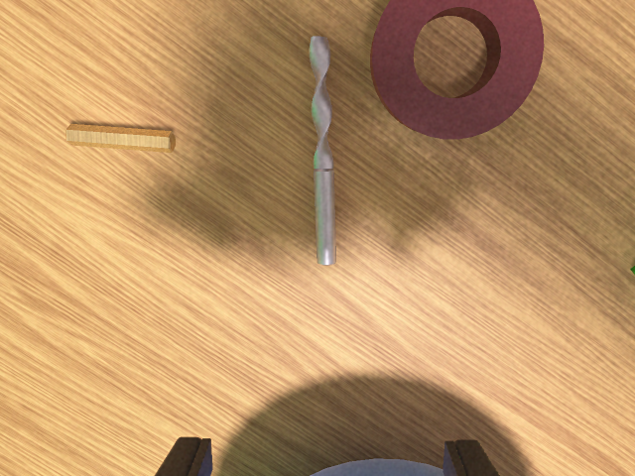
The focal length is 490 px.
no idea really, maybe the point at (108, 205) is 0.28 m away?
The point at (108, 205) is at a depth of 0.23 m.
